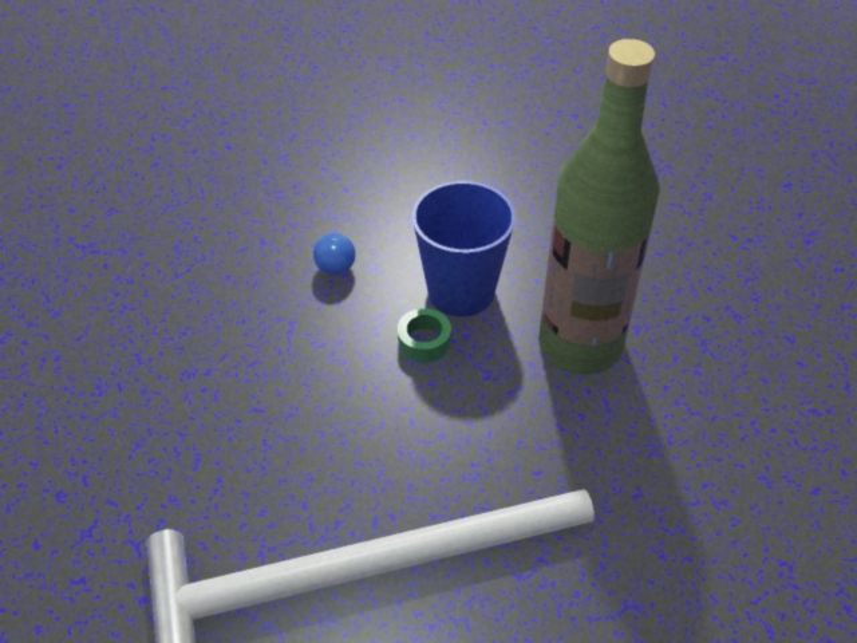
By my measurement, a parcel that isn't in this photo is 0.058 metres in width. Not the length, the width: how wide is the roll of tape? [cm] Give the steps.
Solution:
Distance from the camera ≈ 87.4 cm
Edge pixels: (398, 335), (450, 335)
Apparent span = 450 - 398 = 52 px
Focal length ≈ 1000 px
Actual span = distance from the camera * apparent span / focal length = 87.4 * 52 / 1000 = 4.5 cm
